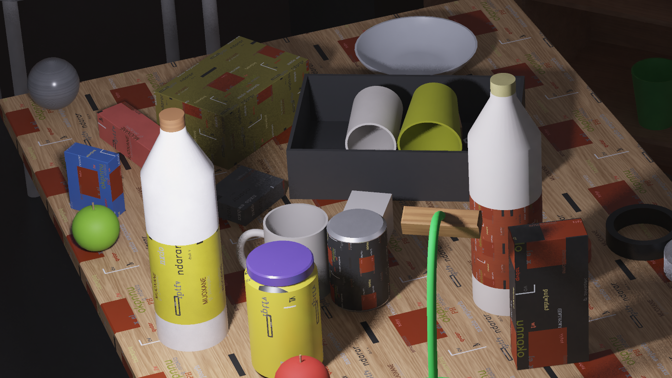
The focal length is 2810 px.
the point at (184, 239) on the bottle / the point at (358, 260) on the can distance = 0.8 ft
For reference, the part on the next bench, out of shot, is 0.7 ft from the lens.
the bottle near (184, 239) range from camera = 10.9 ft
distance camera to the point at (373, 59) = 13.1 ft
